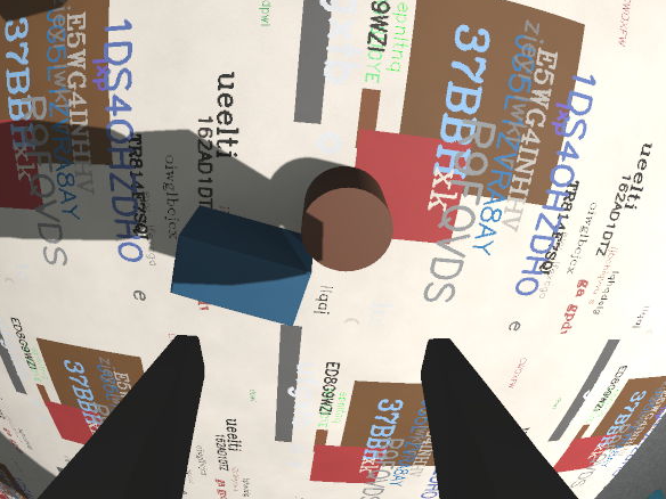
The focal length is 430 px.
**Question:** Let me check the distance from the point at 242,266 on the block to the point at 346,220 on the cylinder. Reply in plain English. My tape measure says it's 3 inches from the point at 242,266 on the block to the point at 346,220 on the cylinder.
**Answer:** 3 inches, going by the figure you gave.

